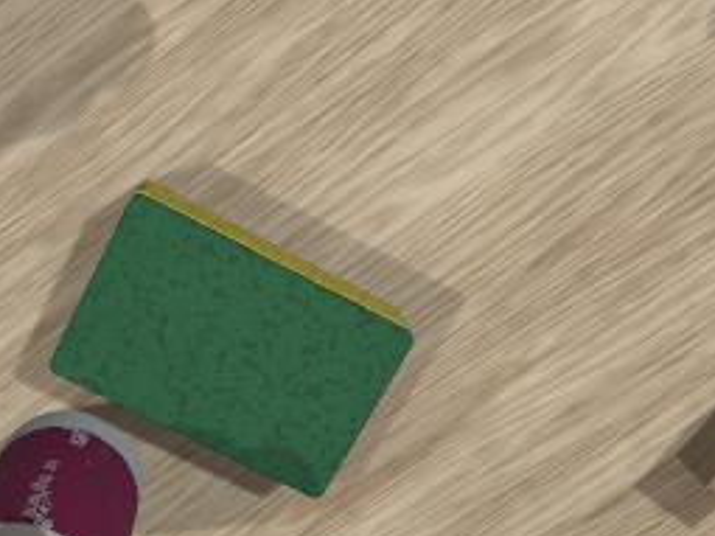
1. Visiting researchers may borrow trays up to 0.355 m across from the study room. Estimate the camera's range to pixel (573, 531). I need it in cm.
38.4 cm
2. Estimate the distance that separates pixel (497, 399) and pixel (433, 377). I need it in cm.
2.5 cm
